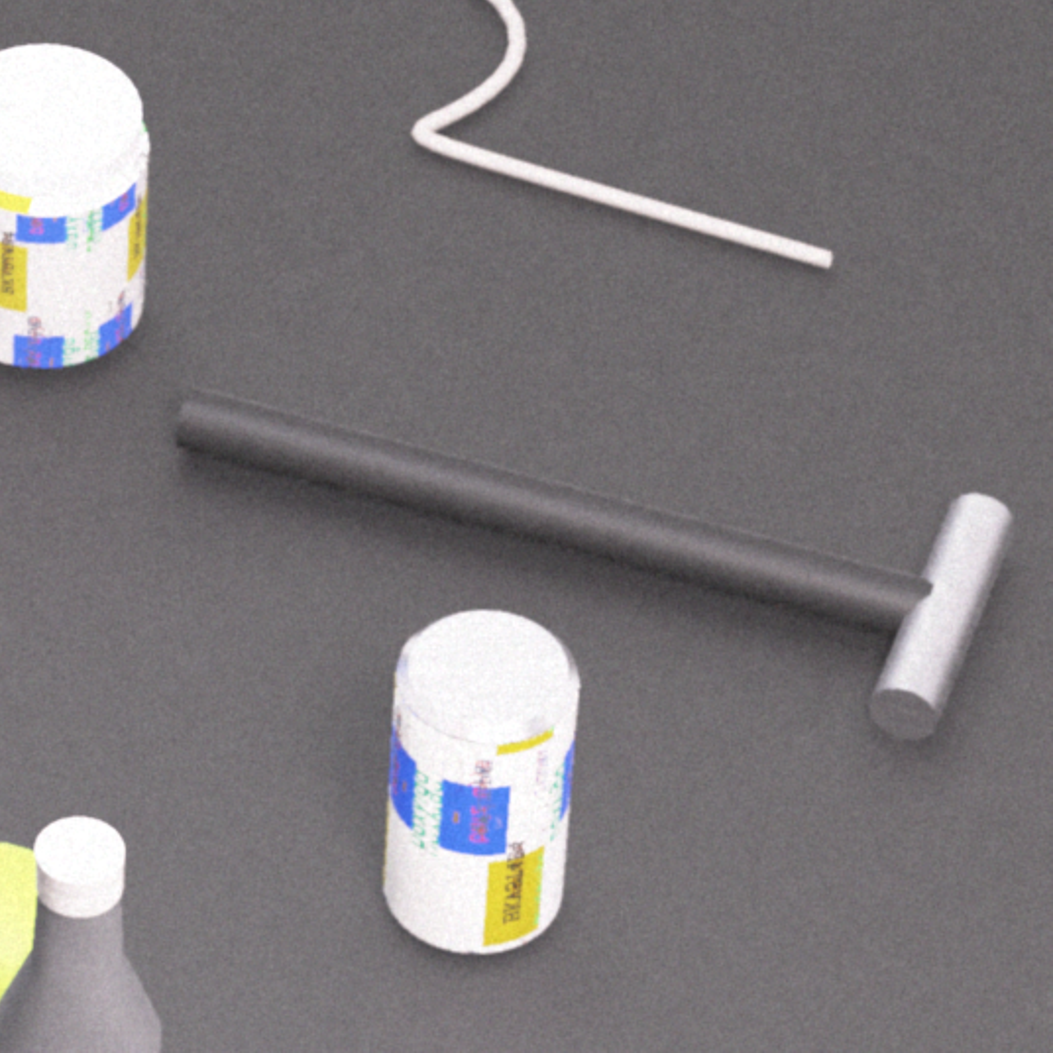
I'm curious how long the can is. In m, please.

Roughly 0.13 m.

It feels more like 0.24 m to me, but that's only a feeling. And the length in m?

Roughly 0.13 m.

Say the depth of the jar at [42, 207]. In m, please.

Roughly 3.58 m.

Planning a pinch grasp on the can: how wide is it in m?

Roughly 0.06 m.

